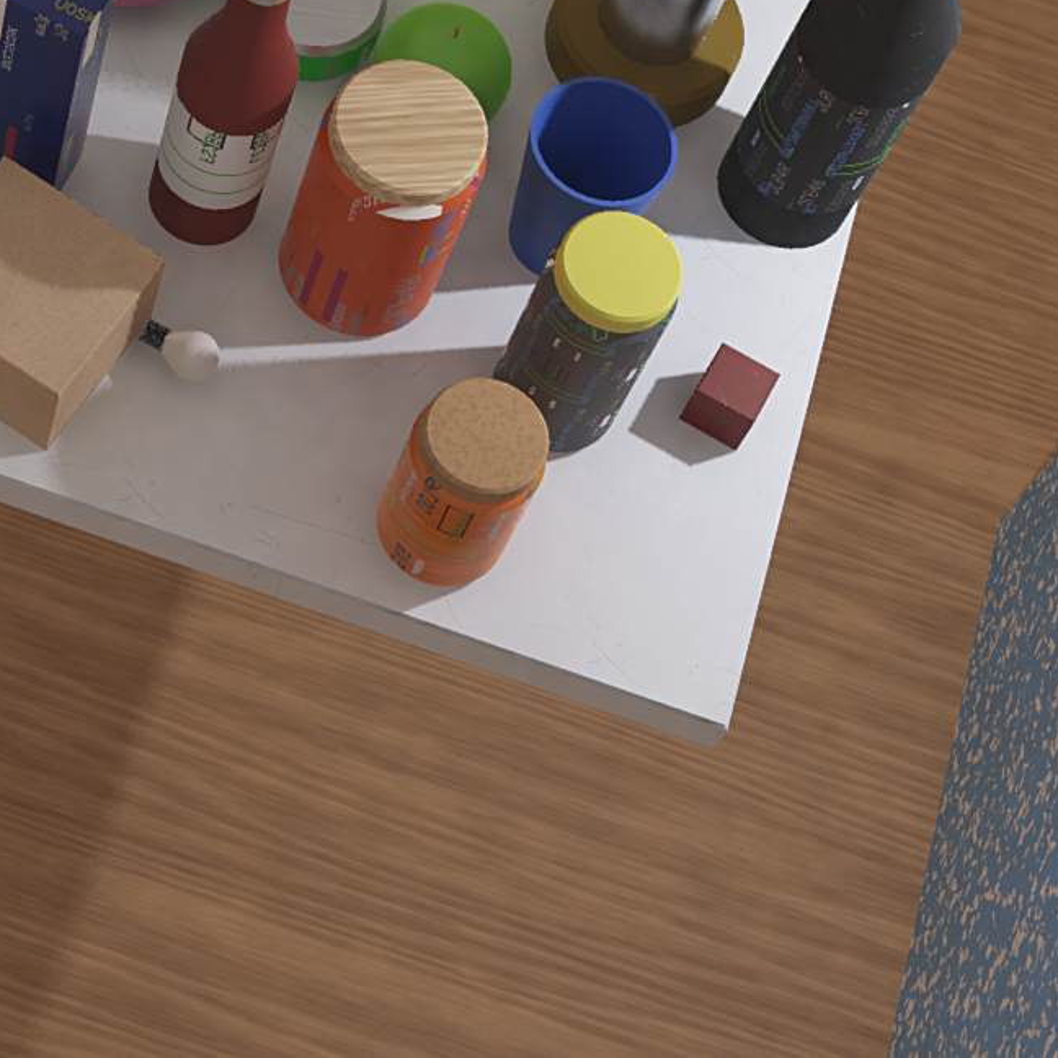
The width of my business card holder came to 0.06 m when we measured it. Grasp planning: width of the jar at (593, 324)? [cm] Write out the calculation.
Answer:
Distance from the camera: about 168.7 cm
Endpoints: (531, 297), (645, 361)
Size in the image = sqrt((645 - 531)^2 + (361 - 297)^2) = 131 px
Focal length: about 3360 px
Real size = distance from the camera * size in the image / focal length = 168.7 * 131 / 3360 = 6.6 cm
